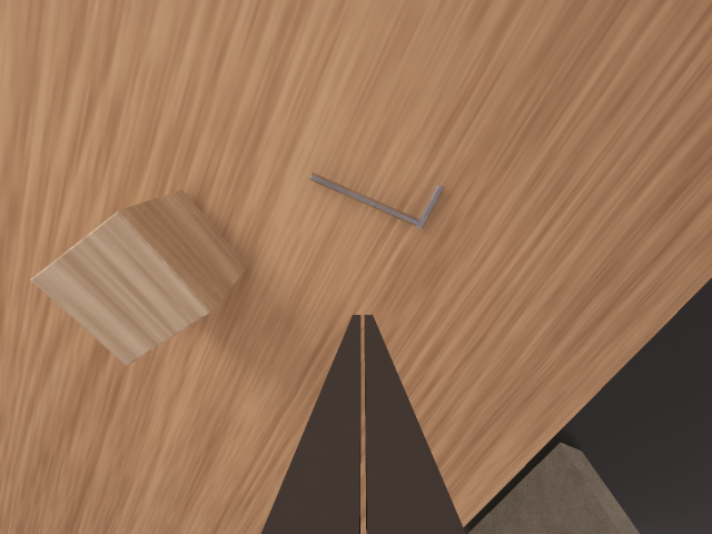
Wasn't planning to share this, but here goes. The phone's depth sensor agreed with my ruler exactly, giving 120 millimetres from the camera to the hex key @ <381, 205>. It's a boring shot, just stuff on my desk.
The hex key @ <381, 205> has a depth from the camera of 120 millimetres.
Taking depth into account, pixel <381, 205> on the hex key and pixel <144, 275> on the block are 77 millimetres apart.
